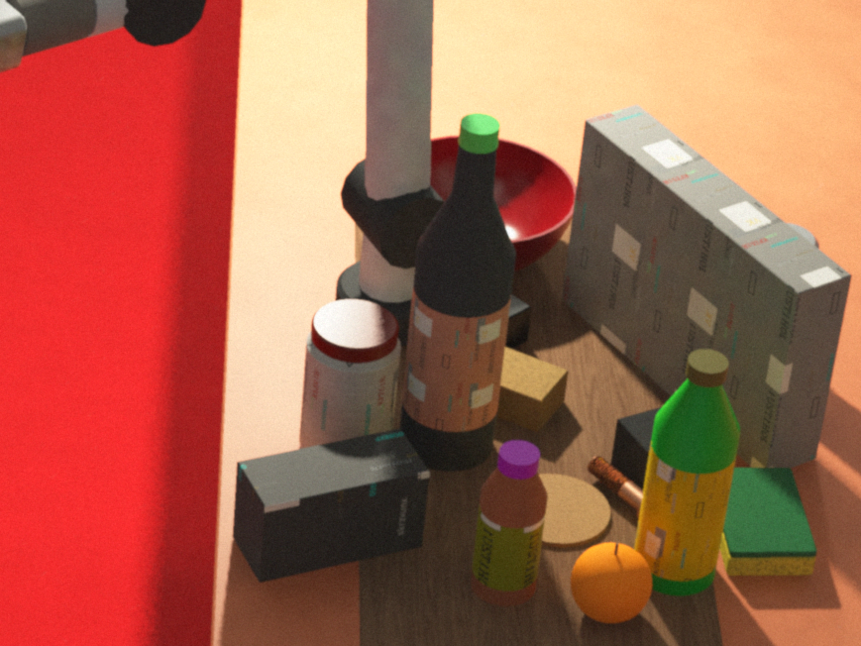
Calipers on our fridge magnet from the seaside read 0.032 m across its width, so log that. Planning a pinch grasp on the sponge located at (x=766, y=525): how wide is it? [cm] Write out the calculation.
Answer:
Distance from the camera ≈ 242.7 cm
Opposite edges: (724, 521), (807, 521)
Size in pixels = 807 - 724 = 83 px
Focal length ≈ 3130 px
Physical size = distance from the camera · size in pixels / focal length = 242.7 · 83 / 3130 = 6.4 cm
